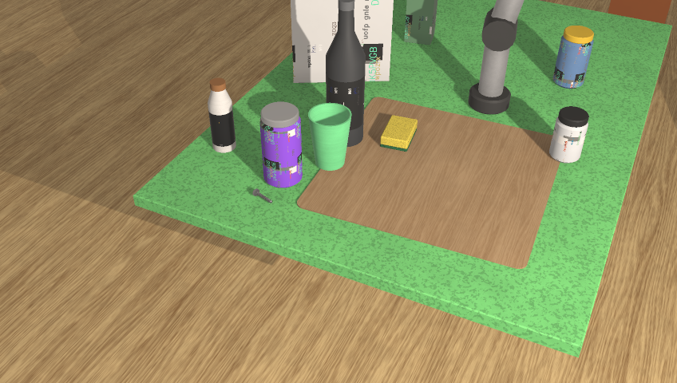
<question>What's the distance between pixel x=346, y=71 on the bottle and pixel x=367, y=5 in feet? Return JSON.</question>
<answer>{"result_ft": 0.9}</answer>
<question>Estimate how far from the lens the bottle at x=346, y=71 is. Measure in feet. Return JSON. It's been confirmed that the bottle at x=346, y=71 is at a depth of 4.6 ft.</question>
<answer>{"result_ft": 4.6}</answer>
